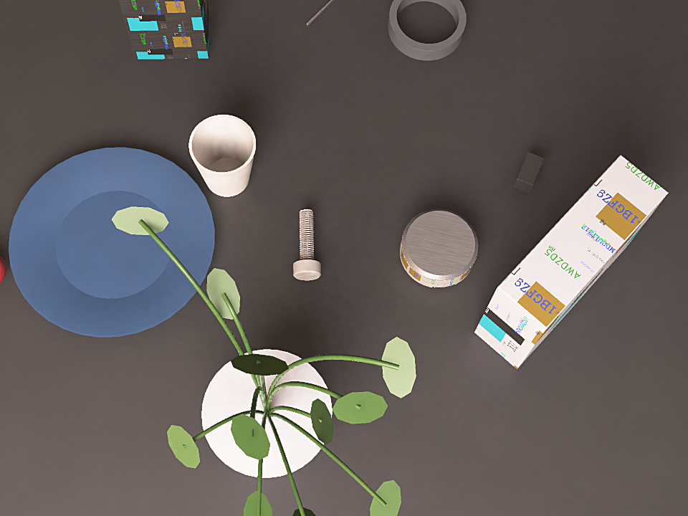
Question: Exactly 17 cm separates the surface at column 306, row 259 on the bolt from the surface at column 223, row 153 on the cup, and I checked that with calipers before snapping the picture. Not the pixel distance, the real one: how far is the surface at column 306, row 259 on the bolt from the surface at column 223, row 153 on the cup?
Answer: 17 cm

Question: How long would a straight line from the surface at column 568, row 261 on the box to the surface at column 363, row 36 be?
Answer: around 43.3 cm

